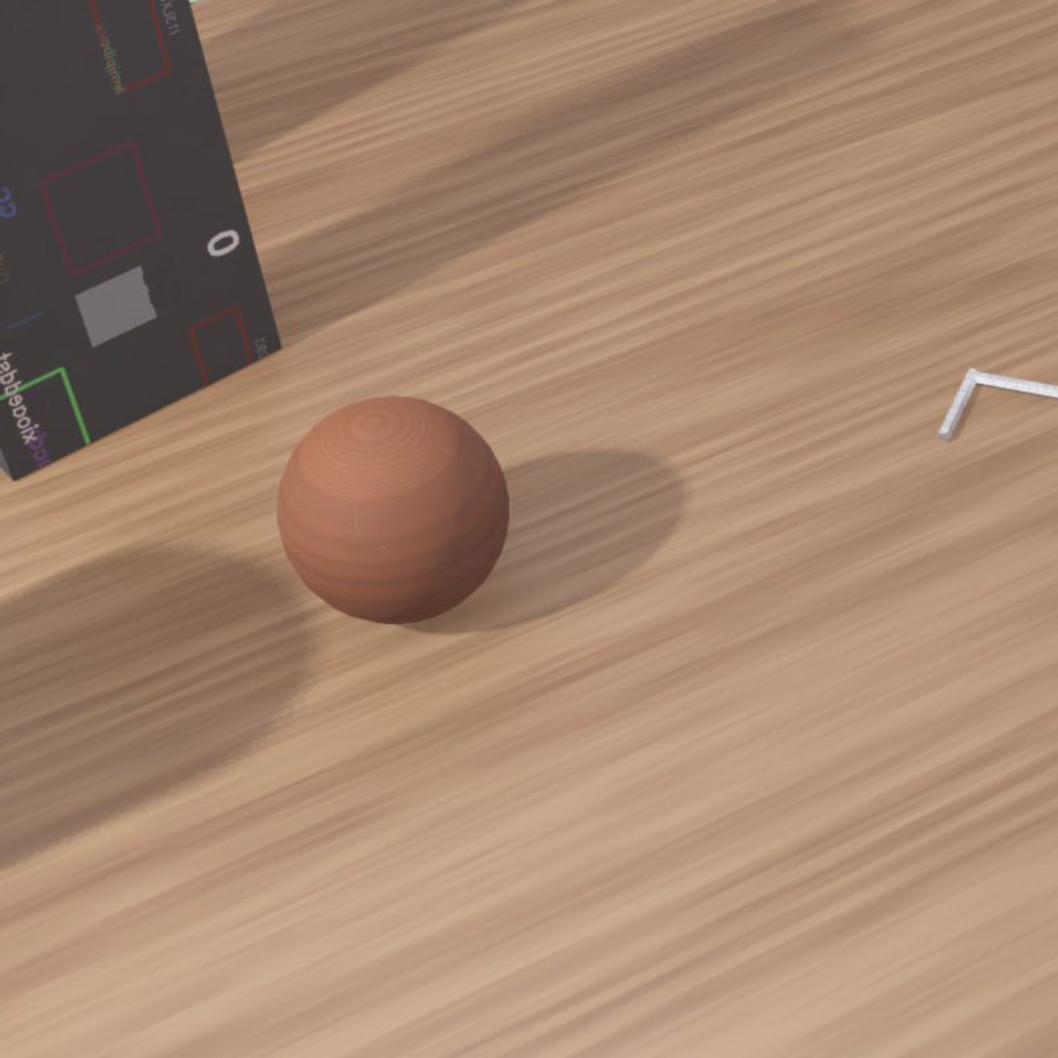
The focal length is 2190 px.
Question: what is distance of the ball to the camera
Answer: 51.8cm

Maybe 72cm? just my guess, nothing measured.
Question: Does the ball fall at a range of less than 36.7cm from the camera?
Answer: no

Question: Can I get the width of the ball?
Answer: 5.5cm

